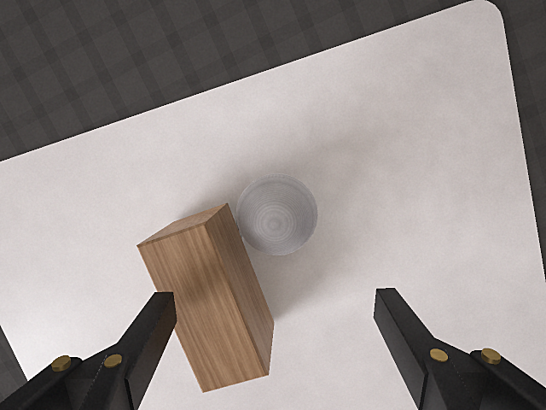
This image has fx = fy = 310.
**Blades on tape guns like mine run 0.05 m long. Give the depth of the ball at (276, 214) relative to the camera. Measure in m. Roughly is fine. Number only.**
0.13

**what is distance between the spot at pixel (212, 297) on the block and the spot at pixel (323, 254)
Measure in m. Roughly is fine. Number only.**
0.07

